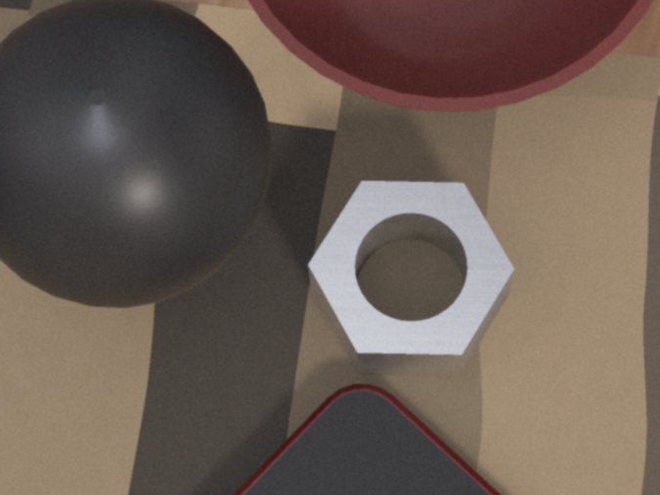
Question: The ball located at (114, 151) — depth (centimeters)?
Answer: Approximately 47 cm

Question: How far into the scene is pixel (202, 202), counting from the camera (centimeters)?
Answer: Approximately 47.9 cm

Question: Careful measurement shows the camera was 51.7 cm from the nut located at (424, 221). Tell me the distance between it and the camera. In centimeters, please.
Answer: 51.7 cm

